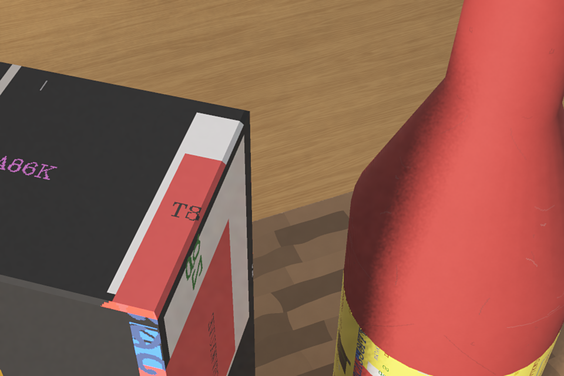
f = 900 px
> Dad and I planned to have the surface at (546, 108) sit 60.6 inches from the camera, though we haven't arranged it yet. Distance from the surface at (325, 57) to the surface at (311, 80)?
Around 3.5 inches
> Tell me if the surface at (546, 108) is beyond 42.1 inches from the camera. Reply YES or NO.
NO
